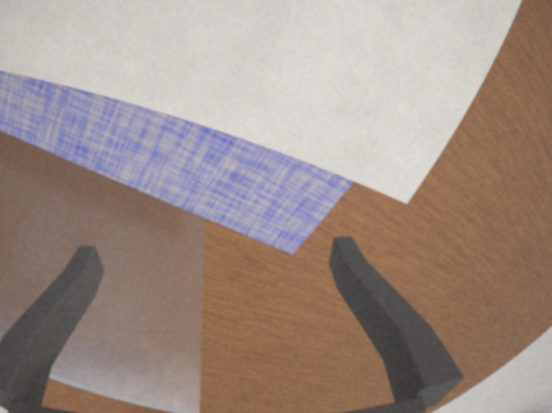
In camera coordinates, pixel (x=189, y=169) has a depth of 12.5in.
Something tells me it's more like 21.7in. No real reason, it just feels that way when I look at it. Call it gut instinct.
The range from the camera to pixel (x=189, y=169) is 12.5in.
